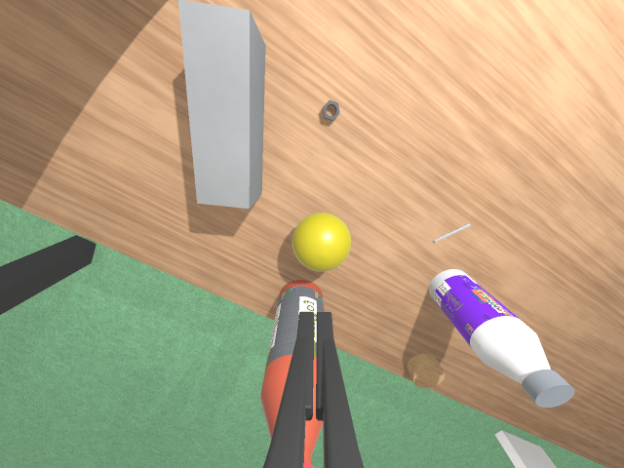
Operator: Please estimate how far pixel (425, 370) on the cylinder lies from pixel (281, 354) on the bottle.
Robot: 27.9cm
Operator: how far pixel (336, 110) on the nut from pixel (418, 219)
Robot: 16.2cm
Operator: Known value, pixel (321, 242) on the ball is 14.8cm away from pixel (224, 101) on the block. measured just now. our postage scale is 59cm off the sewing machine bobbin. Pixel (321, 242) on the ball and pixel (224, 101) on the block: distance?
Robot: 14.8cm
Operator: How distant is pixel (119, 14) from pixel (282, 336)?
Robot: 34.6cm
